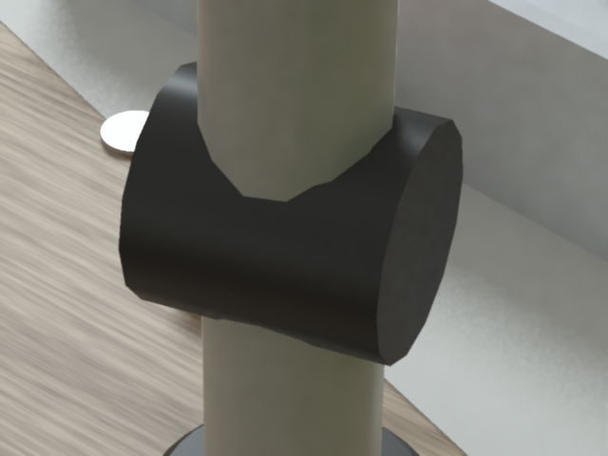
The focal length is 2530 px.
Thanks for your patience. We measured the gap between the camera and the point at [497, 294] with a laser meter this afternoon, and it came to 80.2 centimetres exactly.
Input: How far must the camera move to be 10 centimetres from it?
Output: That comes to 70.2 centimetres.
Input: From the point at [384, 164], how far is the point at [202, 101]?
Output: 4.5 centimetres
